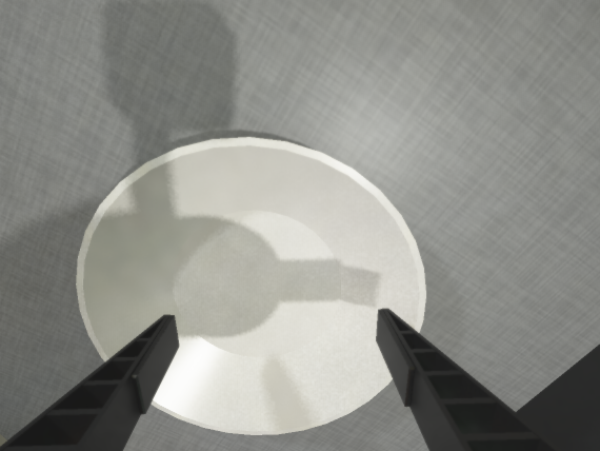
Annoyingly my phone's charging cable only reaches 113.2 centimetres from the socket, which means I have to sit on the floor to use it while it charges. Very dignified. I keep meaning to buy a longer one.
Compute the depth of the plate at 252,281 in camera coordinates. The z-distance from the camera to the plate at 252,281 is 14.9 centimetres.
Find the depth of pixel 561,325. Relative to the camera, pixel 561,325 sits at a depth of 17 centimetres.
